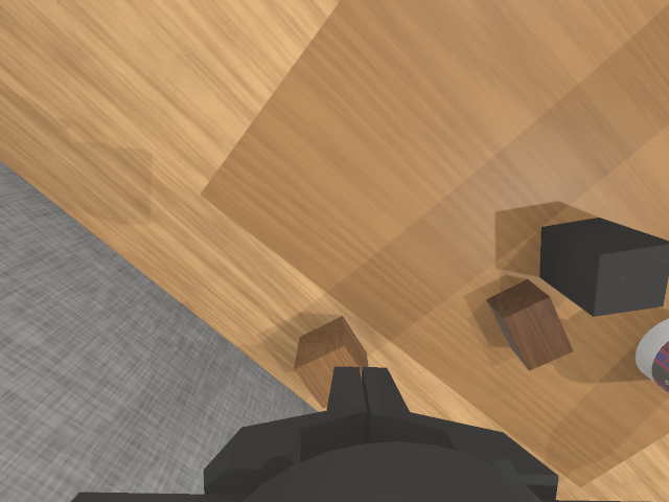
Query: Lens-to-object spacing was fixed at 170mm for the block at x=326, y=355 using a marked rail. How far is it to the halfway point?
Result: 85mm
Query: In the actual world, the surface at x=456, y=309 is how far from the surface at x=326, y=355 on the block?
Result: 81mm
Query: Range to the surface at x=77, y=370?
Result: 332mm
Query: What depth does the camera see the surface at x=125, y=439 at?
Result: 322mm
